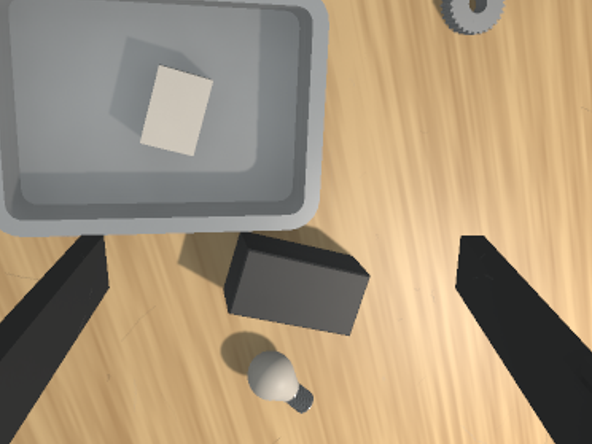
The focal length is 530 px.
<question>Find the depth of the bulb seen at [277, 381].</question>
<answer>10.4 in</answer>
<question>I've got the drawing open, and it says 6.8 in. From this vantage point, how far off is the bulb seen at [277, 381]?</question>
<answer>6.8 in</answer>
